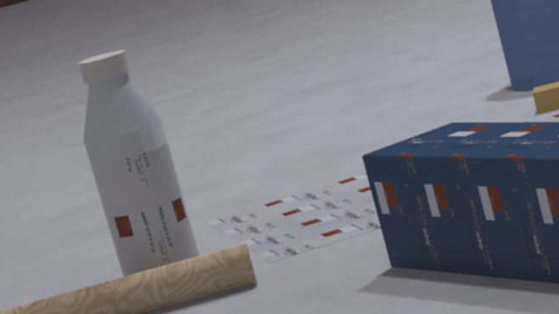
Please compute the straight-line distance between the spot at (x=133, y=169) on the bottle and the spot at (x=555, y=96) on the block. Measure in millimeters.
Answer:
434 millimeters
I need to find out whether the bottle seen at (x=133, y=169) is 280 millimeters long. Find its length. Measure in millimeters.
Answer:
135 millimeters
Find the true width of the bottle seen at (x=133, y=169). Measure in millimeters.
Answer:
50 millimeters
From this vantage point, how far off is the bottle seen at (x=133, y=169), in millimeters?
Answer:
1395 millimeters
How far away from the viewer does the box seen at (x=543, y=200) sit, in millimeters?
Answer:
1171 millimeters
